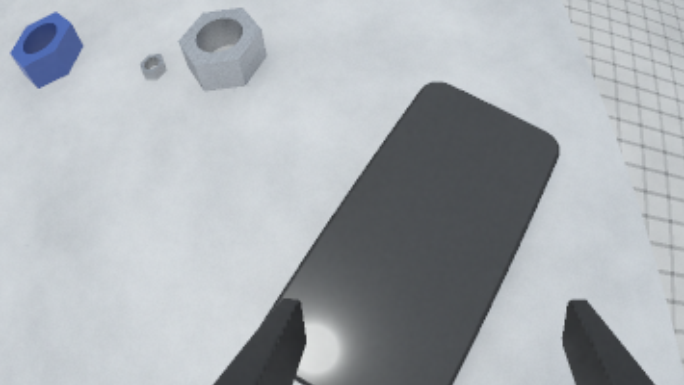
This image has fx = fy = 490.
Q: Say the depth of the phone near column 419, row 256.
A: 19.3 cm
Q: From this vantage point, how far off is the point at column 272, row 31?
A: 26.5 cm
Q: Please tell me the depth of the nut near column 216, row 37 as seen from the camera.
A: 25.4 cm
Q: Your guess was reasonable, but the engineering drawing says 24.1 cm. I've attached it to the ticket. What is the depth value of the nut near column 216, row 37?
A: 24.1 cm
